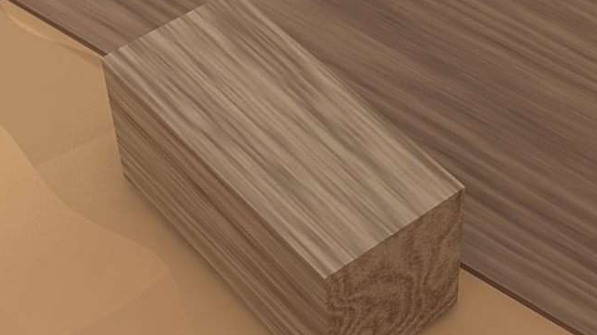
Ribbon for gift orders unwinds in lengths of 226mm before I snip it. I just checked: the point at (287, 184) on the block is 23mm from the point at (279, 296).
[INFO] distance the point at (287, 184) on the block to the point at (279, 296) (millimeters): 23
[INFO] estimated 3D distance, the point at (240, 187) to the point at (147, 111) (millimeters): 30
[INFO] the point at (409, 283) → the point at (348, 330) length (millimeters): 15
